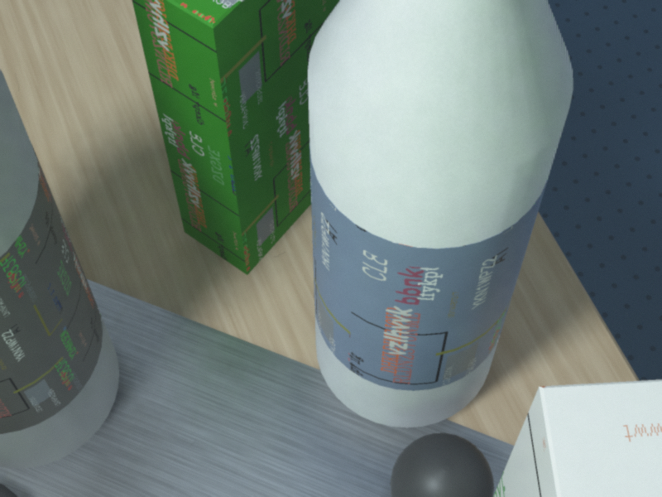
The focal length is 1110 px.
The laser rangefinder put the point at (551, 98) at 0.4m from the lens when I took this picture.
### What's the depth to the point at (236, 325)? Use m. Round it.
0.65

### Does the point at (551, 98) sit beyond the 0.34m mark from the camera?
Yes

